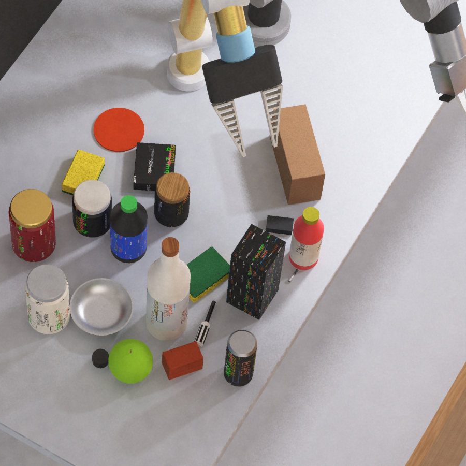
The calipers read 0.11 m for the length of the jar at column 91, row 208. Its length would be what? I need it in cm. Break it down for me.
Actual size = 11.0 cm, as given
There's nothing to calculate: the length is 11.0 cm.
